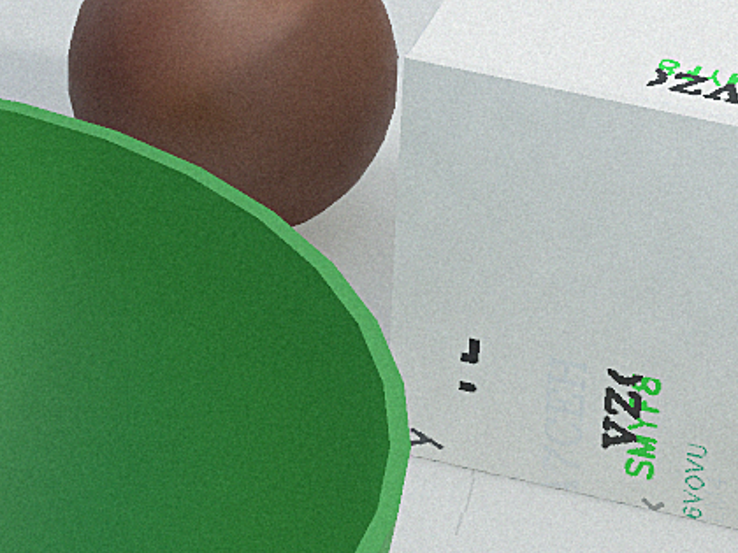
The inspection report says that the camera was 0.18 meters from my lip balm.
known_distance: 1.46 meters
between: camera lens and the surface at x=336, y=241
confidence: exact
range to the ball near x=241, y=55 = 1.41 meters
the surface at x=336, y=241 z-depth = 1.46 meters
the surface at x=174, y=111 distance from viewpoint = 1.41 meters
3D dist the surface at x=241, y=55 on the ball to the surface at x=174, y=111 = 0.02 meters
